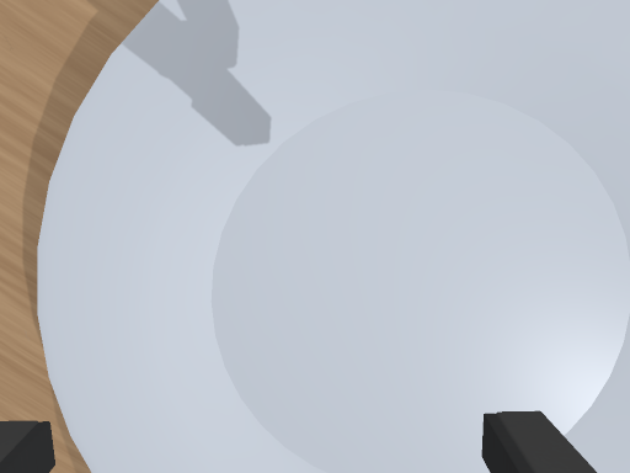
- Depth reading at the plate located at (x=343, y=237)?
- 7.5in
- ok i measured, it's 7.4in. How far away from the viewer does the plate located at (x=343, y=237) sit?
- 7.4in
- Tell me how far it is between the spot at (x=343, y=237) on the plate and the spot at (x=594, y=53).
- 3.9in
